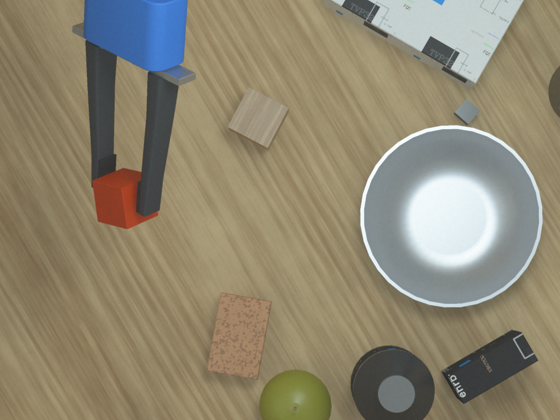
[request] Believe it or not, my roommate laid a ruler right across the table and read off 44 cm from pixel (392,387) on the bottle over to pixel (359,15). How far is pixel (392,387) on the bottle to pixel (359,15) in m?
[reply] It comes to 0.44 m.
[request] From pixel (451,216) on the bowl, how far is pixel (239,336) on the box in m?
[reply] Straight line: 0.29 m.
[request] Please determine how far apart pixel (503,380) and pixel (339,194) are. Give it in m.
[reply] It comes to 0.3 m.
